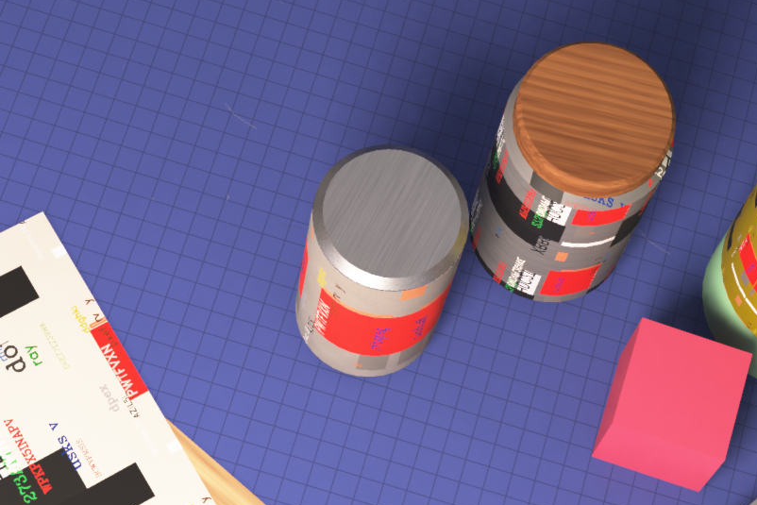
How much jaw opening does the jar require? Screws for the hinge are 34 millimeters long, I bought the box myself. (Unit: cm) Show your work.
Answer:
Depth ≈ 99.0 cm
Edges: (497, 134), (645, 209)
Size in the image = √((645 - 497)² + (209 - 134)²) = 166 px
Focal length ≈ 2300 px
True size = depth · size in the image / focal length = 99.0 · 166 / 2300 = 7.1 cm
